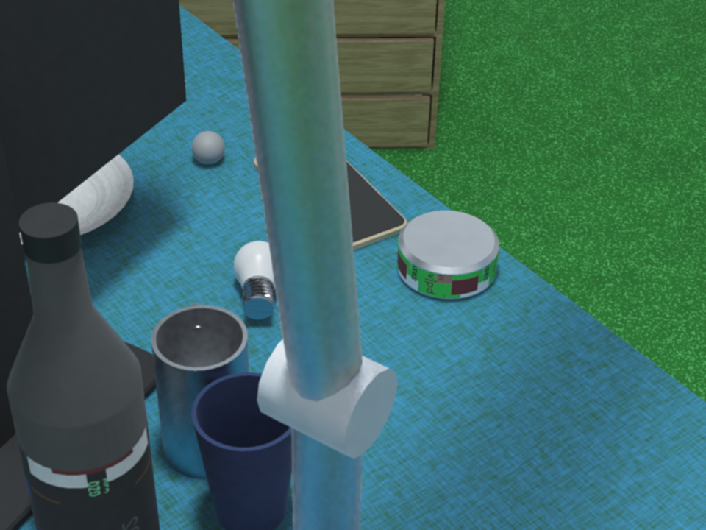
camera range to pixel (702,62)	282 cm
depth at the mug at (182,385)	88 cm
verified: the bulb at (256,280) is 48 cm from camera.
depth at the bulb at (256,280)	48 cm
